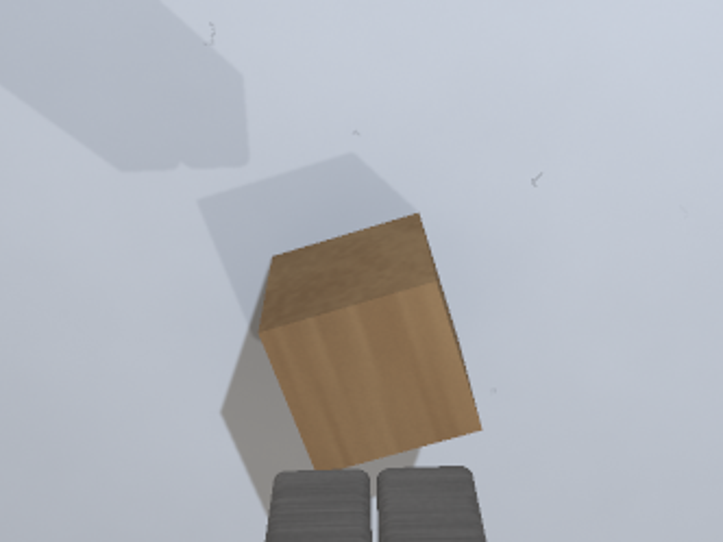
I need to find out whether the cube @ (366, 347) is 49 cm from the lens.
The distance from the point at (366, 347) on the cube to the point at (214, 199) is 5.4 cm.
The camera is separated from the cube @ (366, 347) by 16.8 cm.
